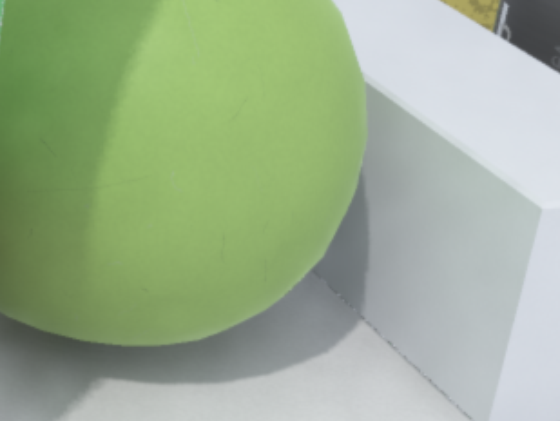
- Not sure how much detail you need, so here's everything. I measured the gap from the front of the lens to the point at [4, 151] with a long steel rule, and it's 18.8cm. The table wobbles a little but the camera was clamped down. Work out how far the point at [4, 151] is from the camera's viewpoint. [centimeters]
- 18.8cm
